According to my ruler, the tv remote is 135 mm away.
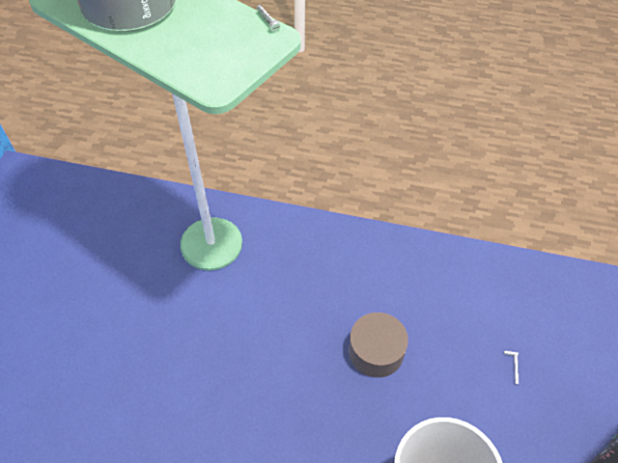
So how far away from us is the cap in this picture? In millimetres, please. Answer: Estimated at 579 mm.
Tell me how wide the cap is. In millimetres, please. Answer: roughly 51 mm
